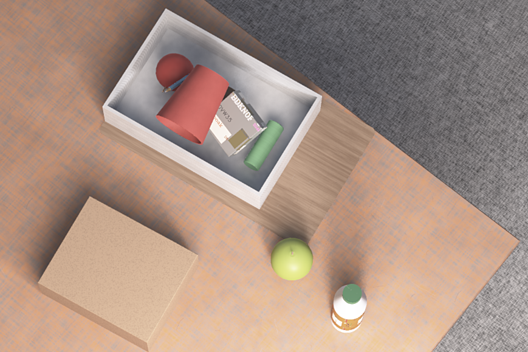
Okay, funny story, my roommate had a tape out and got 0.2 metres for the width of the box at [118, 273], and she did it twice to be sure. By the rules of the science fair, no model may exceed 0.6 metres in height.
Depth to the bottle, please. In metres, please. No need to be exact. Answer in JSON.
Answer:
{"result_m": 3.1}
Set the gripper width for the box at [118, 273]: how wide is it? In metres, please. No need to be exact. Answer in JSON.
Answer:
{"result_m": 0.2}
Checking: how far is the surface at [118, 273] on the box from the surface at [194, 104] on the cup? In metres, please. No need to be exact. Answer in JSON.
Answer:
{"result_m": 0.3}
